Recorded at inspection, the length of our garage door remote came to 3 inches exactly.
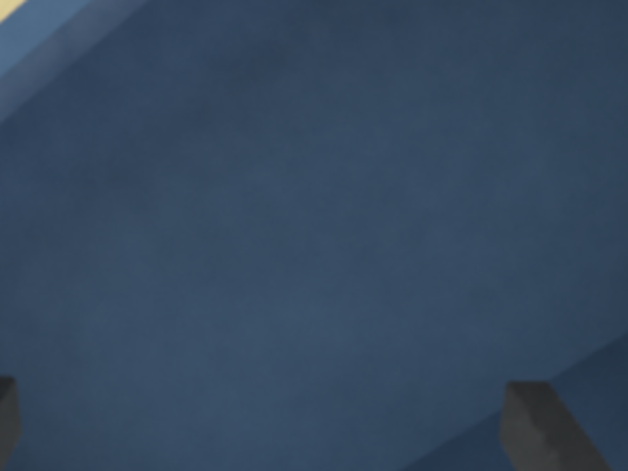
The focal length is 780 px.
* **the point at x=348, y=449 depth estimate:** 8 inches
